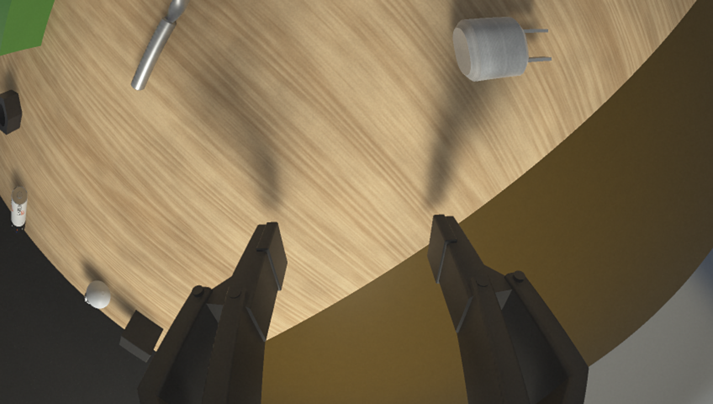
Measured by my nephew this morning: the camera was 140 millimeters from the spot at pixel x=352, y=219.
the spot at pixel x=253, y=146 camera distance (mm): 120
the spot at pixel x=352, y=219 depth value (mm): 140
